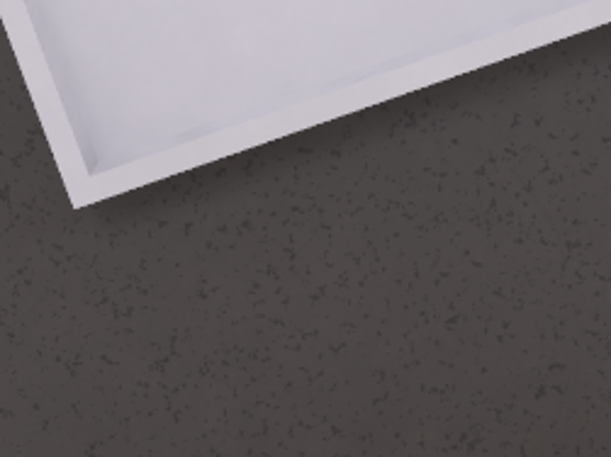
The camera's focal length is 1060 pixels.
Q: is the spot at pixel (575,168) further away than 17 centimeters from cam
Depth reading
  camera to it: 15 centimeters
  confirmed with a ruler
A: no
